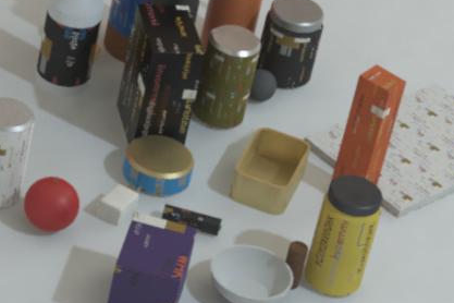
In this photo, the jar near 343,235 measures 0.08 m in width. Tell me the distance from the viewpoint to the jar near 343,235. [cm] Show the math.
True span ≈ 8.0 cm (your figure)
Opposite edges: (316, 228), (372, 243)
Span in the image = √((372 - 316)² + (243 - 228)²) = 58 px
Focal length ≈ 2480 px
Depth = focal length · true span / span in the image = 2480 · 8.0 / 58 = 342.1 cm
